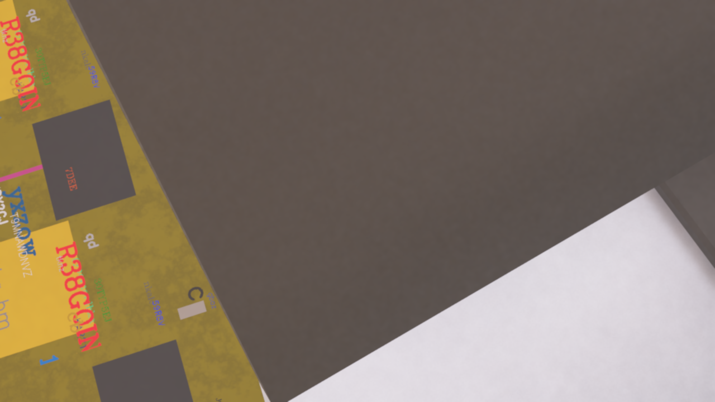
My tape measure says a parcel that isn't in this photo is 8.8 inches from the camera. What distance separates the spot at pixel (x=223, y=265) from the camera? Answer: around 12.9 inches
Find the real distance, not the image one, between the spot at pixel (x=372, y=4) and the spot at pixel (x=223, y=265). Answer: around 3.4 inches
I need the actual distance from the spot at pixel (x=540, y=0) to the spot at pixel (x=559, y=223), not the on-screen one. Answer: around 5.5 inches
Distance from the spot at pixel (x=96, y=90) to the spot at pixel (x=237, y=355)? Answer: around 11.9 inches
